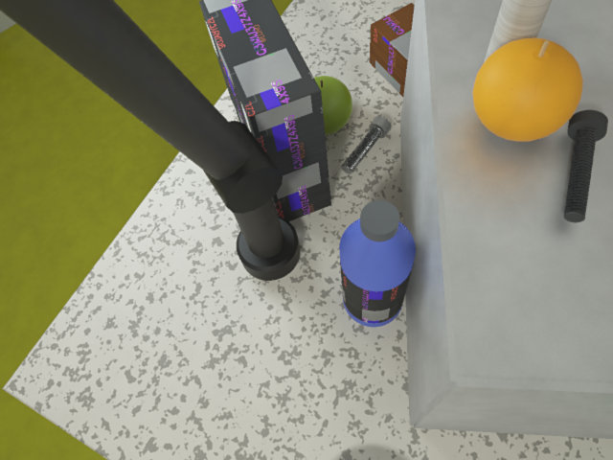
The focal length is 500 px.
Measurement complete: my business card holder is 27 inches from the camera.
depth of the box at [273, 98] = 16.9 inches.
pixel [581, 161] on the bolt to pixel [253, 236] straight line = 11.6 inches.
